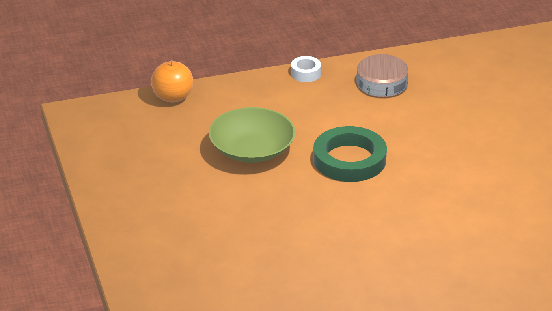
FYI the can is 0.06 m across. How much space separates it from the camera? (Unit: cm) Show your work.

True span = 6.0 cm, as given
Edge pixels: (357, 75), (407, 75)
Span in pixels = 407 - 357 = 50 px
Focal length ≈ 1830 px
Depth = focal length × true span / span in pixels = 1830 × 6.0 / 50 = 219.6 cm
